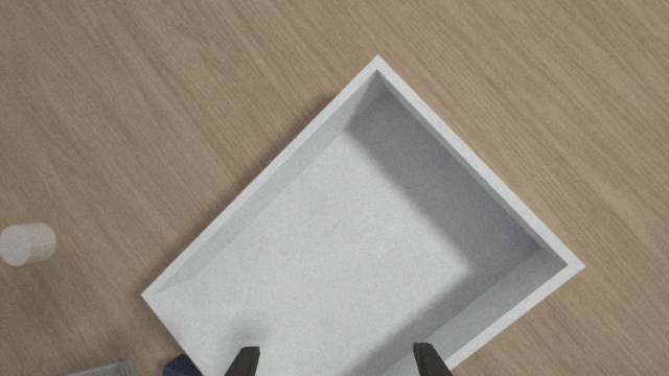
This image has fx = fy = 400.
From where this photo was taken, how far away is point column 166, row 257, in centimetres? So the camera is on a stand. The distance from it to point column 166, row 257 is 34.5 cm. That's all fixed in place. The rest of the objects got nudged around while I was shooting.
34.5 cm
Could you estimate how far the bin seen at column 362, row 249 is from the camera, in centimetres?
30.2 cm
